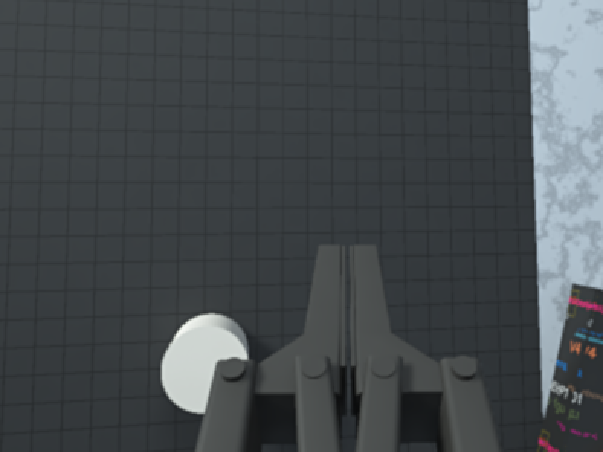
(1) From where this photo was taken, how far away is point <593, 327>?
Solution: 27.8 cm
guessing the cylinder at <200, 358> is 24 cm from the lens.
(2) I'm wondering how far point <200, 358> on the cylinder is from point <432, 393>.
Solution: 15.8 cm
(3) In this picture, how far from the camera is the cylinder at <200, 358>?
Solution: 25.1 cm
